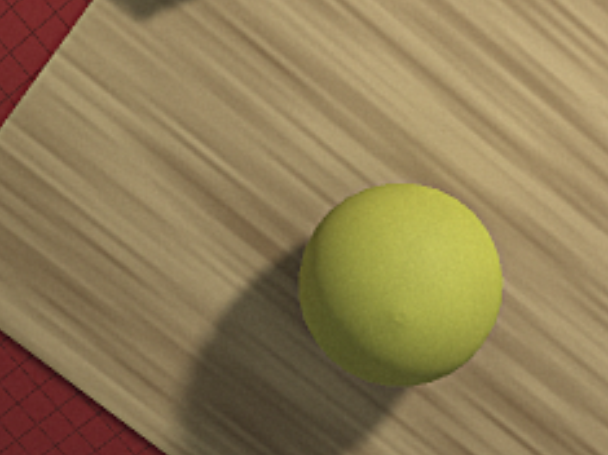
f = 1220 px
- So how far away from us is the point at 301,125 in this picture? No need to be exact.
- Somewhere near 36 centimeters.
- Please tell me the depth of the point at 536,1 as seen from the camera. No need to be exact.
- I'd say 35 centimeters.
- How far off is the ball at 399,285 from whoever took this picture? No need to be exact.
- The depth is 31 centimeters.
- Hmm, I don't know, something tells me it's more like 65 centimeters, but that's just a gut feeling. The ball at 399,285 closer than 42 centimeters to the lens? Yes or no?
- Yes
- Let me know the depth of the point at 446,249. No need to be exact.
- It's about 32 centimeters away.
